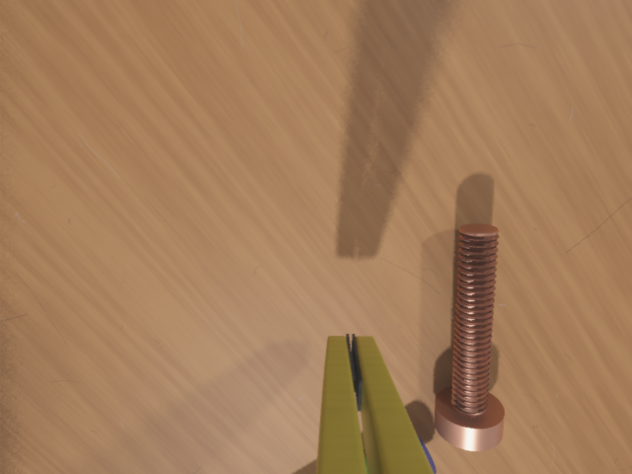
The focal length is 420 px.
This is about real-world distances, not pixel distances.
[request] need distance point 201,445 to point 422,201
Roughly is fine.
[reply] Approximately 13 cm.
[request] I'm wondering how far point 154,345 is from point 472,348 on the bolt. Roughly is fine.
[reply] Approximately 11 cm.
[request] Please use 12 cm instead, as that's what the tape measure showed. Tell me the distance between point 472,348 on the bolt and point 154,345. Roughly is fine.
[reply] 12 cm.
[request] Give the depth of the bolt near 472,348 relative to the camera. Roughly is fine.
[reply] Approximately 15 cm.
